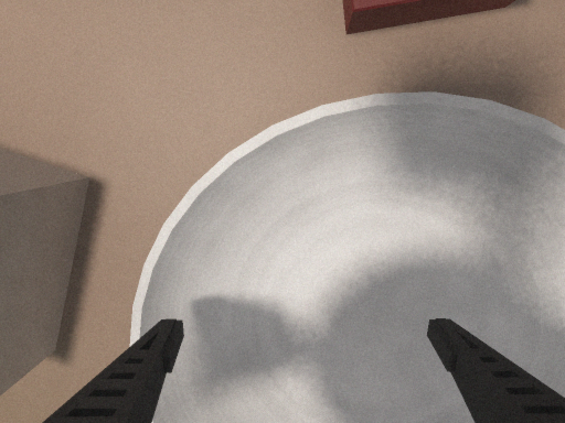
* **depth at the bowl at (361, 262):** 14.9cm
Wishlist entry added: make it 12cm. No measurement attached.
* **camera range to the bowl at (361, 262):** 14.9cm
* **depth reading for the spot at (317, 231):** 14.8cm
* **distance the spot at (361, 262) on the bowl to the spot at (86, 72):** 12.7cm
